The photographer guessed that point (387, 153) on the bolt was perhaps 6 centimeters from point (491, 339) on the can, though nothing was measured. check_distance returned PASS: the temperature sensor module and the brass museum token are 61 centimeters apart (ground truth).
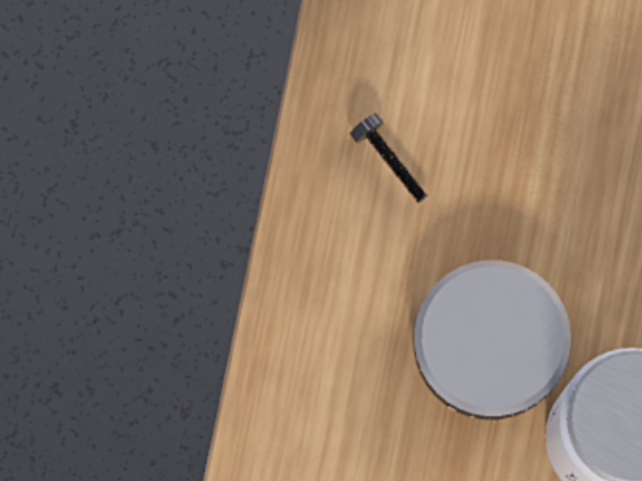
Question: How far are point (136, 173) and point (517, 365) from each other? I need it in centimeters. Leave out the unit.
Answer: 99

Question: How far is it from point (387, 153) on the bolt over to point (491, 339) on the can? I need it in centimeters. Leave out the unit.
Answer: 12

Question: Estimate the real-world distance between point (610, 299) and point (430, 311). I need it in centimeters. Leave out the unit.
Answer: 11

